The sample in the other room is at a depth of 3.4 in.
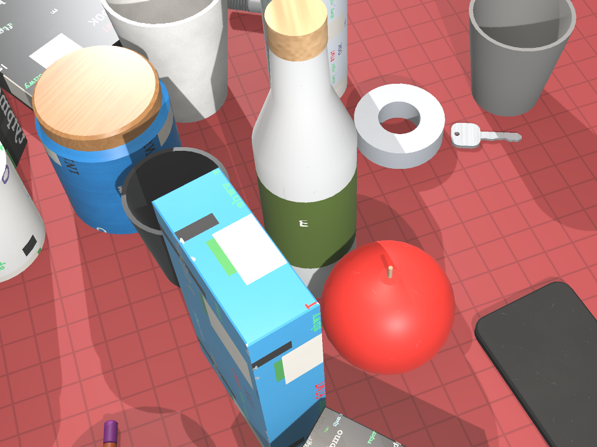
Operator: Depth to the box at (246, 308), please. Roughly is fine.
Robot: That's 15 in.
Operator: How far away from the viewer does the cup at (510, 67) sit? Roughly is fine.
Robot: 24 in.
